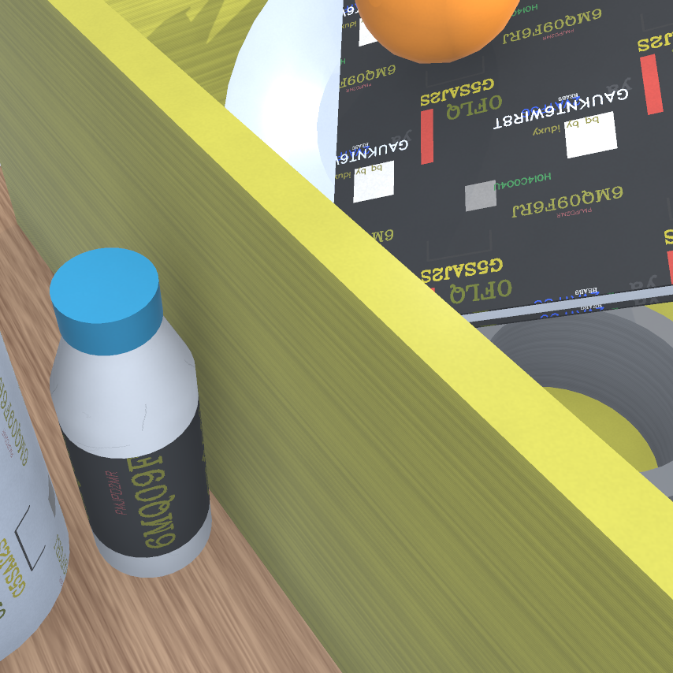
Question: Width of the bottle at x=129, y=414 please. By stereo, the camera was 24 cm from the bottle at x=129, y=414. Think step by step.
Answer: Depth ≈ 24.0 cm (as stated)
Opposite edges: (58, 421), (199, 404)
Size in the image = √((199 − 58)² + (421 − 404)²) = 142 px
Focal length ≈ 890 px
Actual size = depth × size in the image ÷ focal length = 24.0 × 142 ÷ 890 = 3.8 cm
